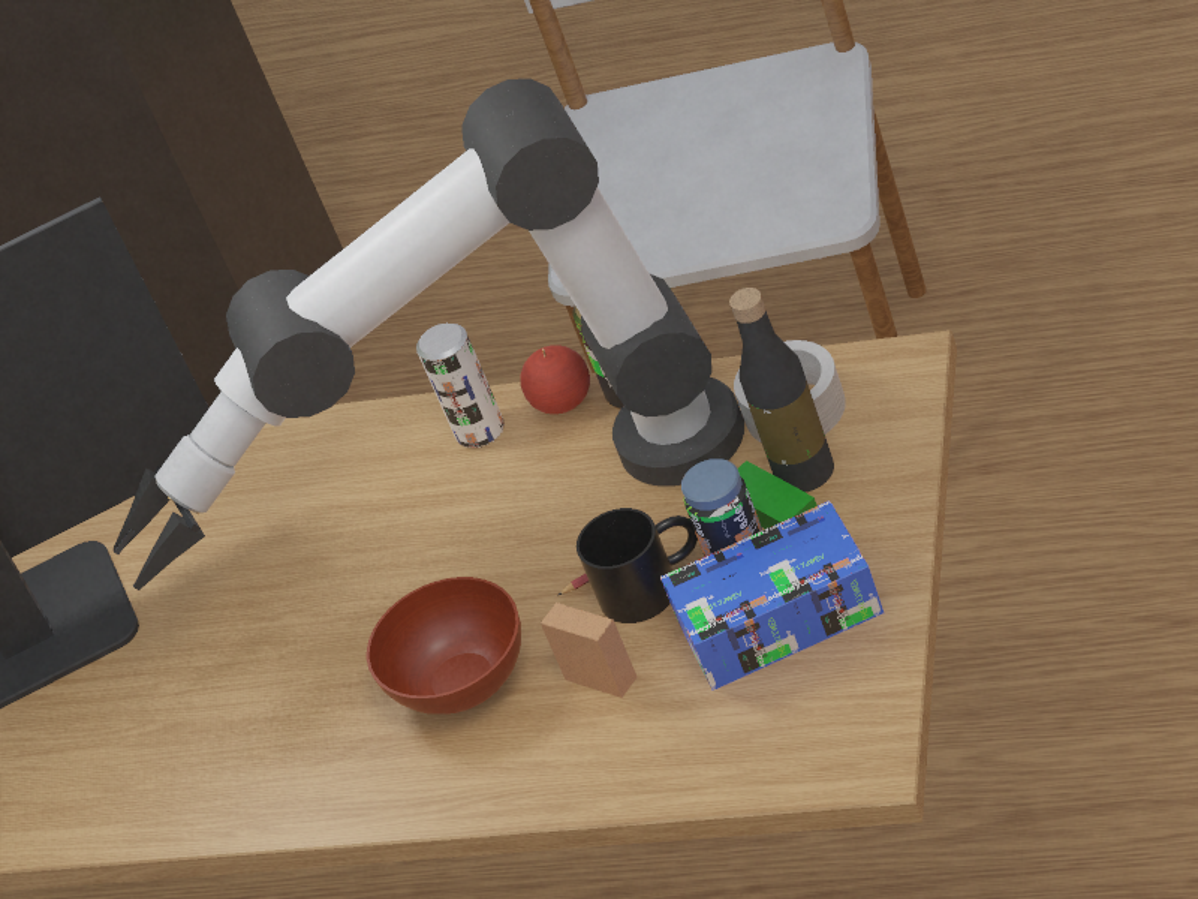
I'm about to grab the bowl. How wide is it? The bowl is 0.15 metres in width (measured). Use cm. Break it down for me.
Physical span = 15.0 cm (given)
So the width is 15.0 cm.
